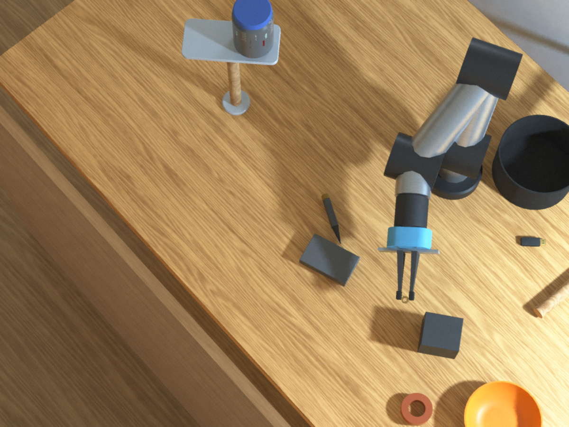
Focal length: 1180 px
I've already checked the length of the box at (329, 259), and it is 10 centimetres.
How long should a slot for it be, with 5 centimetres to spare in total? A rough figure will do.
That would be 15 centimetres.
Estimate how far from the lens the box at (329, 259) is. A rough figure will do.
It's 225 centimetres away.
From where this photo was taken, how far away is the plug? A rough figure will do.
That's 227 centimetres.
